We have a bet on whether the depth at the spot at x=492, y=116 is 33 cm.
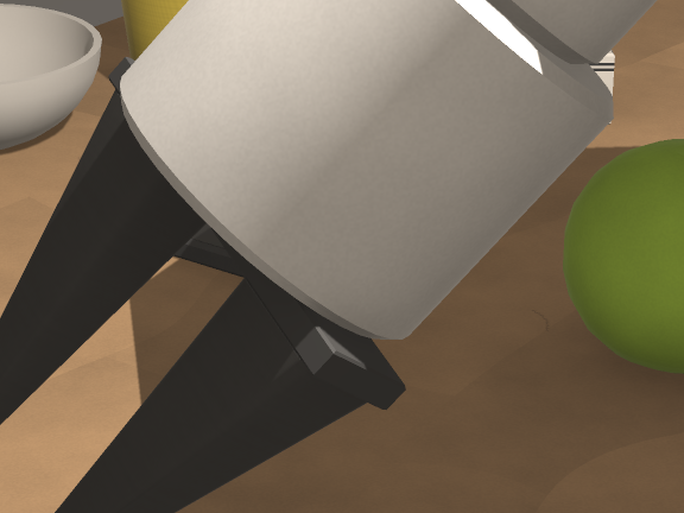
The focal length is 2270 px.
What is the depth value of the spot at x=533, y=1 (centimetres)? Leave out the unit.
37.7

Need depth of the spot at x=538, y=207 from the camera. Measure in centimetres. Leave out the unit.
80.1

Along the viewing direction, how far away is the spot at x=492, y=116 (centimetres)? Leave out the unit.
37.5

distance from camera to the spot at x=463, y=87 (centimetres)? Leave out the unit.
37.2

